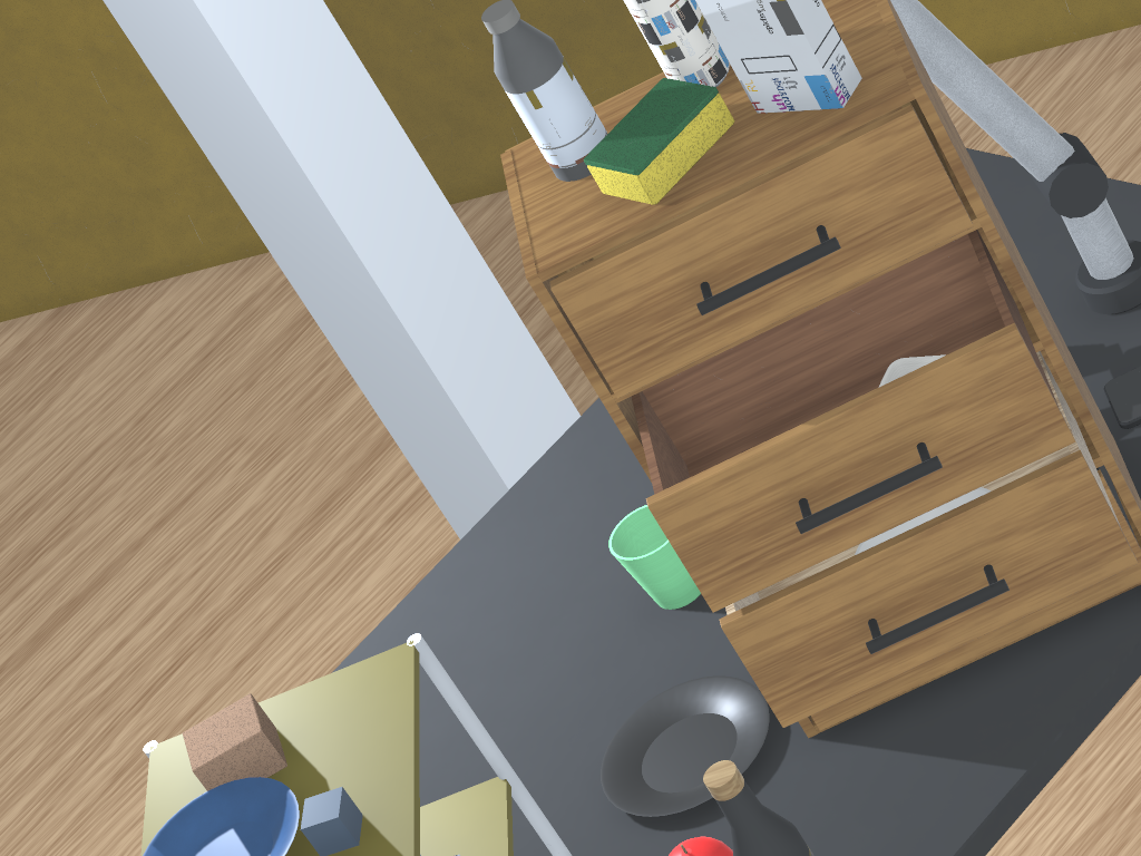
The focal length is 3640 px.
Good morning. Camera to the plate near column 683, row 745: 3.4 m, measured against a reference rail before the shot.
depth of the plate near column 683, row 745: 3.4 m.
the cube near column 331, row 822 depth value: 2.91 m.
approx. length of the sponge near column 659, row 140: 0.12 m.
